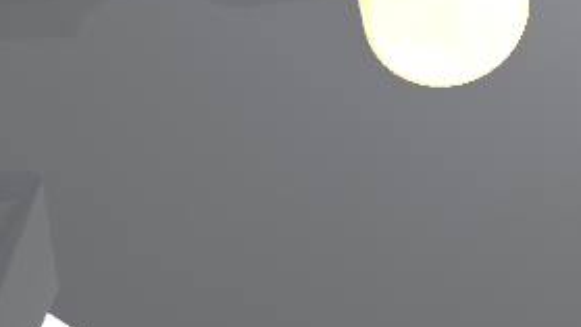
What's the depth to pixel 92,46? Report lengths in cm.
Pixel 92,46 sits about 27.5 centimeters away.
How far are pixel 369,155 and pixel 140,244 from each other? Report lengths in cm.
~9.1 centimeters
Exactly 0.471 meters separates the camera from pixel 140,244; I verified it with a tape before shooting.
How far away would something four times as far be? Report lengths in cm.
It works out to 188.4 centimeters.
